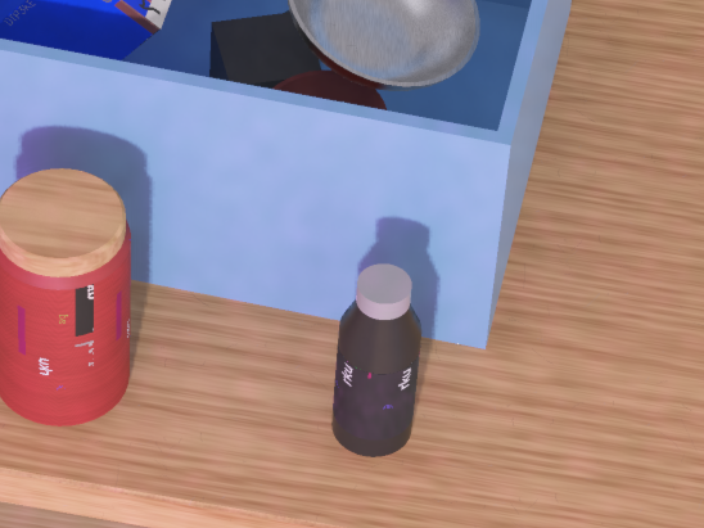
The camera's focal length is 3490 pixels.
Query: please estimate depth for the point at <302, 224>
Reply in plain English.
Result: It's 2.01m away.
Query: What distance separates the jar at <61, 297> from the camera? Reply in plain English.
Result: The depth is 1.91m.
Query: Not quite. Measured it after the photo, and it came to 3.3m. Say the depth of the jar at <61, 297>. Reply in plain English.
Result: I'll go with the given 3.3m.
